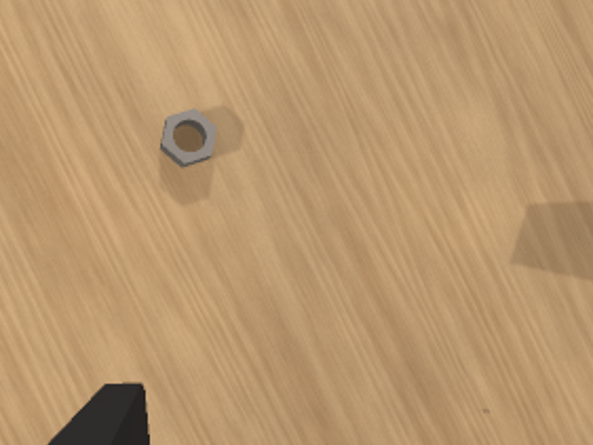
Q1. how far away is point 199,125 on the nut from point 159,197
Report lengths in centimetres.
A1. 2.1 cm

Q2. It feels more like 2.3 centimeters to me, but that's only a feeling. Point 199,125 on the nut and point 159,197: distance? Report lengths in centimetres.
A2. 2.1 cm

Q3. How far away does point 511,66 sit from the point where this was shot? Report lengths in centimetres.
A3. 24.5 cm

